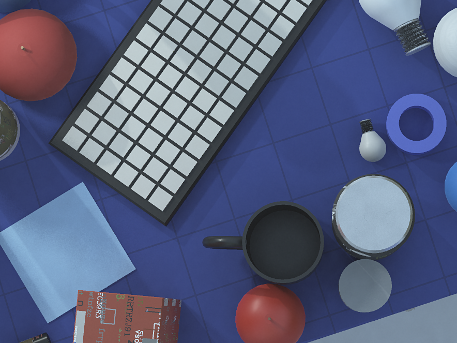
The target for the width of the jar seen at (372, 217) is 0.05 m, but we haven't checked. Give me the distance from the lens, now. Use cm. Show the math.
Physical size ≈ 6.8 cm
Opposite edges: (332, 213), (414, 220)
Size in pixels = √((414 - 332)² + (220 - 213)²) = 82 px
Focal length ≈ 1930 px
Depth = focal length · physical size / size in pixels = 1930 · 6.8 / 82 = 160.0 cm
